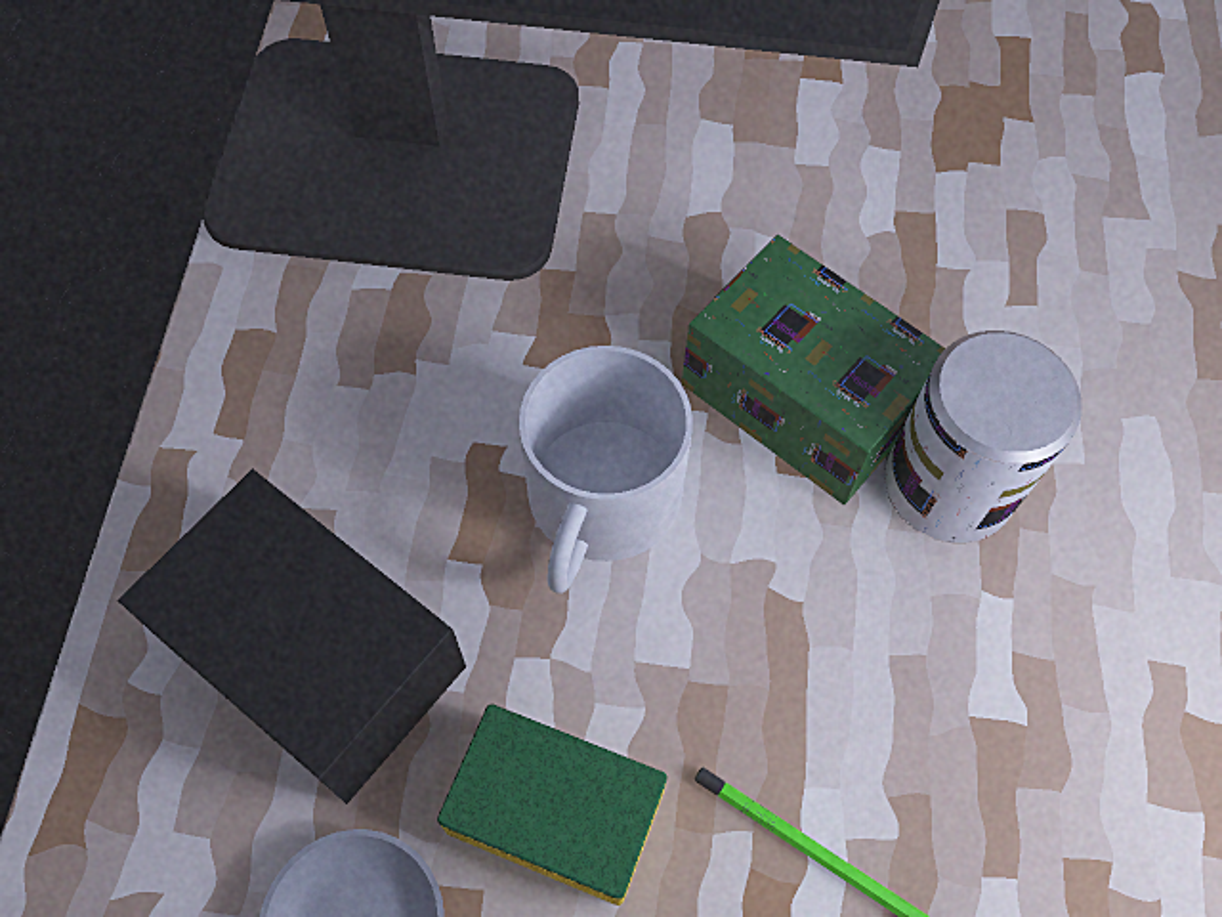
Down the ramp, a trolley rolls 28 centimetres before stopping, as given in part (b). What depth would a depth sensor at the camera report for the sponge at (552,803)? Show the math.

Real size: about 6.4 cm
Edges: (527, 867), (579, 738)
Apparent size = sqrt((579 - 527)^2 + (867 - 738)^2) = 139 px
Focal length: about 1200 px
Distance from the camera = focal length * real size / apparent size = 1200 * 6.4 / 139 = 55.3 cm
